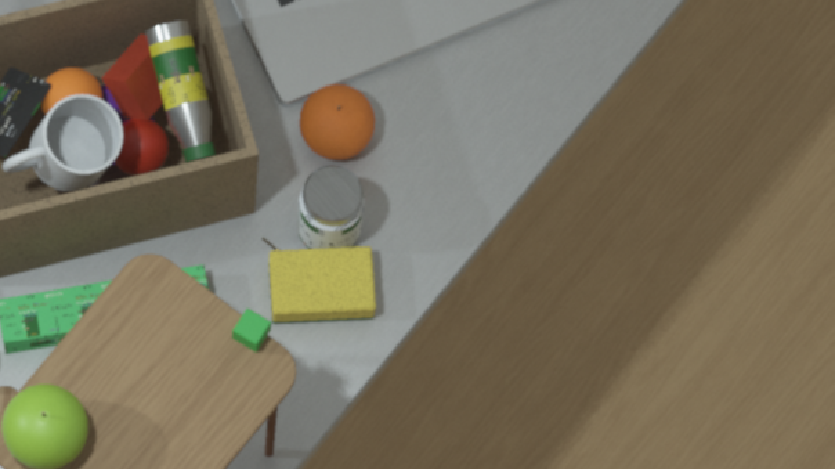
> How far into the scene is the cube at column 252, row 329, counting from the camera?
349cm
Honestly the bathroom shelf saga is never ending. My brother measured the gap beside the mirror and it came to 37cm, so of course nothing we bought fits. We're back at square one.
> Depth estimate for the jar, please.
372cm
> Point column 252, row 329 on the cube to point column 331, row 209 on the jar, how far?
27cm
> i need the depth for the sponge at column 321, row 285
377cm
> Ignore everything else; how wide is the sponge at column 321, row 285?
7cm
